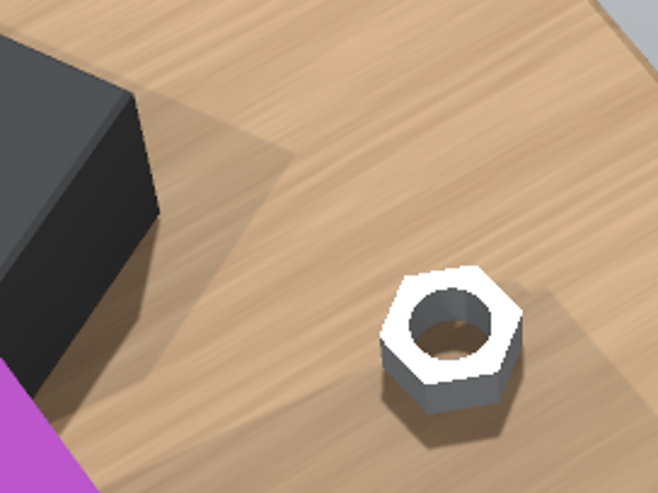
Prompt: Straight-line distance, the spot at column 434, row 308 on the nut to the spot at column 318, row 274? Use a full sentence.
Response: As the crow flies, the spot at column 434, row 308 on the nut to the spot at column 318, row 274 is 18 mm.

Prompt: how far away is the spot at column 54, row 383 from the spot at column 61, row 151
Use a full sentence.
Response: As the crow flies, the spot at column 61, row 151 to the spot at column 54, row 383 is 35 mm.

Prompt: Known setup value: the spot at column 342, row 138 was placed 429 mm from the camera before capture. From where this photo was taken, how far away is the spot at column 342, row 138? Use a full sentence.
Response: The depth of the spot at column 342, row 138 is 429 mm.

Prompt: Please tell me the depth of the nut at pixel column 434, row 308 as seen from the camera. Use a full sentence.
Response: The distance from the camera to the nut at pixel column 434, row 308 is 409 mm.

